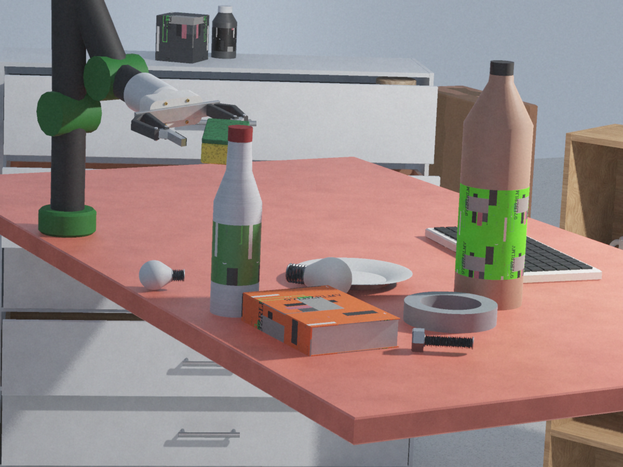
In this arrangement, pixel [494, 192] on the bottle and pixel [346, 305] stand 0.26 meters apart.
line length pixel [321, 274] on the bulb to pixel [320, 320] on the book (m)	0.22
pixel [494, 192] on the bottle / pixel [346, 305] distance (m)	0.26
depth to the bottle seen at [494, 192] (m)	2.55
